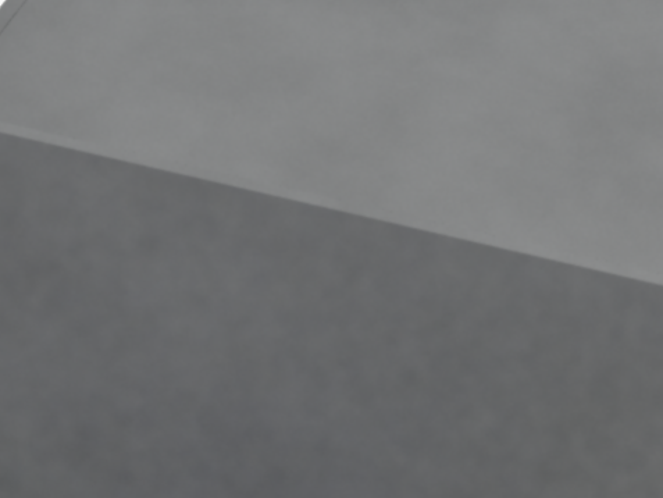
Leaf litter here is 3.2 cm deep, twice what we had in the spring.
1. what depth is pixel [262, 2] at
The camera is 39 cm from pixel [262, 2].
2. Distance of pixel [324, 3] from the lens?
Around 39.2 cm.
